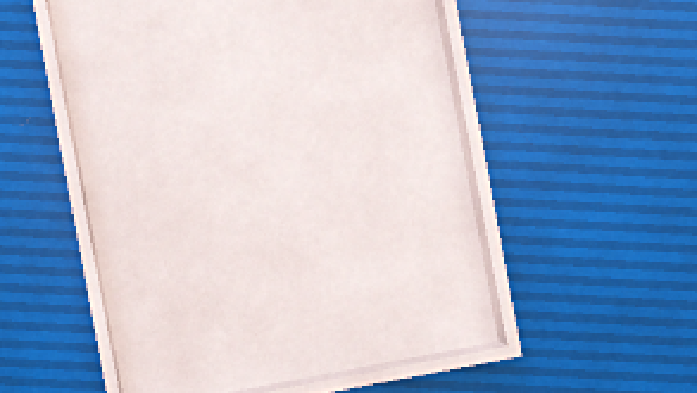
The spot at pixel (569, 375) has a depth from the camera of 38.6 cm.
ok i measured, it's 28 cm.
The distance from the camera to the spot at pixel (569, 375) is 28 cm.
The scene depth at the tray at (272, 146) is 25.6 cm.
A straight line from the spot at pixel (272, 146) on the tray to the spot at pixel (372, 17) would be 5.5 cm long.
